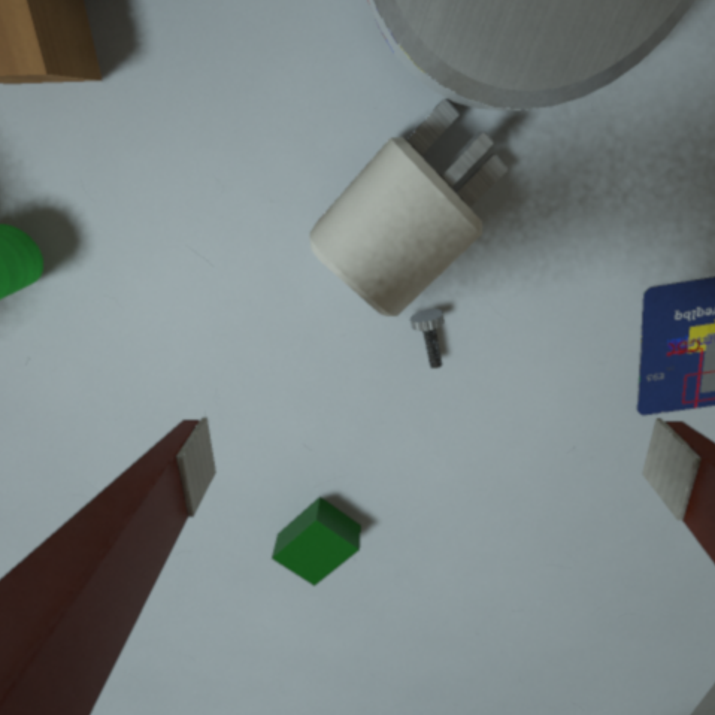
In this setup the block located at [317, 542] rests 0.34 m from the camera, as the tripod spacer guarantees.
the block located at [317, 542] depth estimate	0.34 m
